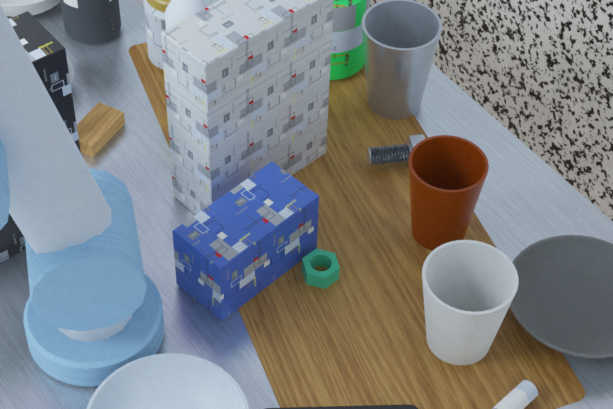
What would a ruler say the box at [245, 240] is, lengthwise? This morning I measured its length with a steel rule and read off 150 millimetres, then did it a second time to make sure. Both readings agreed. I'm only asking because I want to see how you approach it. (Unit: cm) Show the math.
Actual span = 15.0 cm, as given
Answer: 15.0 cm
